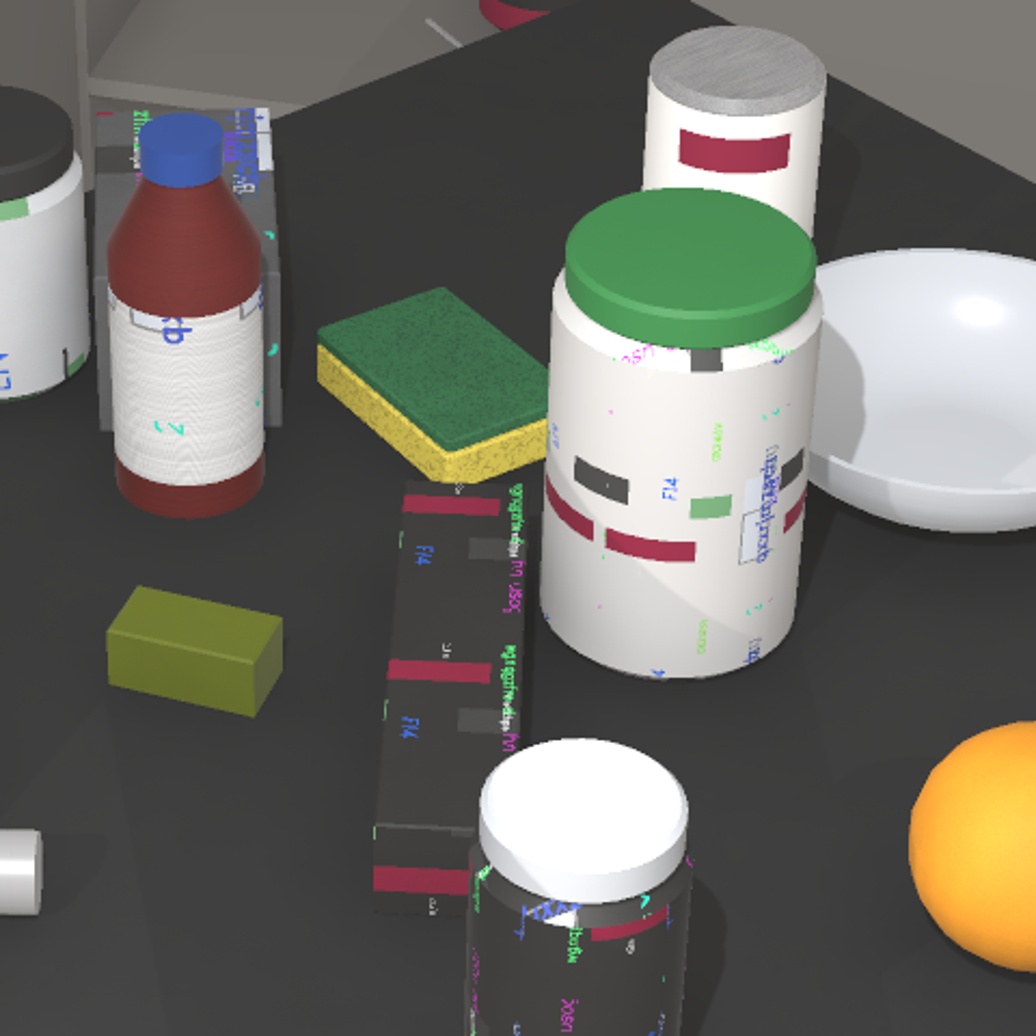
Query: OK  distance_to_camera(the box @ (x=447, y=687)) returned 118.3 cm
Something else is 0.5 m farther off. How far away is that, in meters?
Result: 1.683
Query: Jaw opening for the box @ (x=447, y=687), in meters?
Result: 0.043
